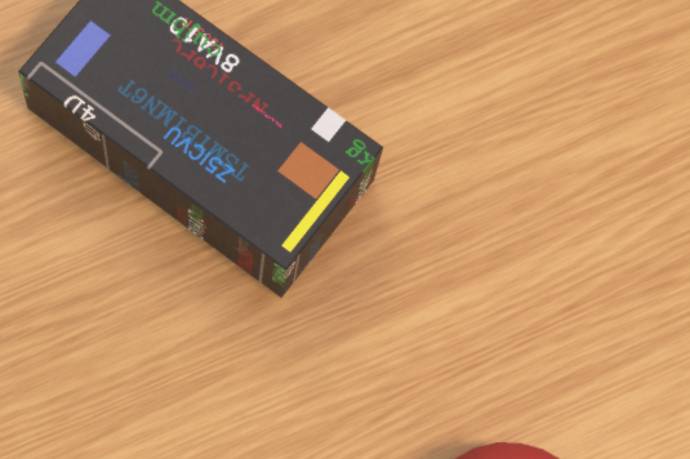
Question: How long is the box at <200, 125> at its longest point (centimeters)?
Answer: 14

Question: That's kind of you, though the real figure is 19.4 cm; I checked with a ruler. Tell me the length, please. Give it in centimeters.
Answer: 19.4

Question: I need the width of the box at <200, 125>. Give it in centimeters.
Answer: 10.5

